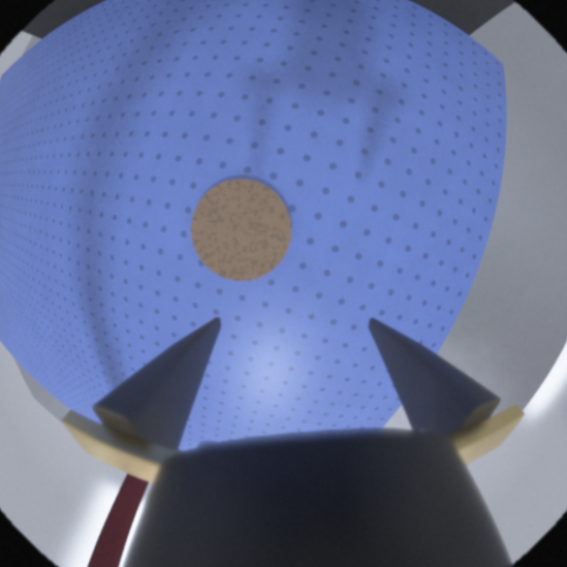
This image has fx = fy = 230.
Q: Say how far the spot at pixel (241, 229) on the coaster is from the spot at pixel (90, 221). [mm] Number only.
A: 182
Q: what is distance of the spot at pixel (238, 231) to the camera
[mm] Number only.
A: 178
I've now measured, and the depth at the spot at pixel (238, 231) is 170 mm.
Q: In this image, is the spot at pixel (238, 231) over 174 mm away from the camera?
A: No
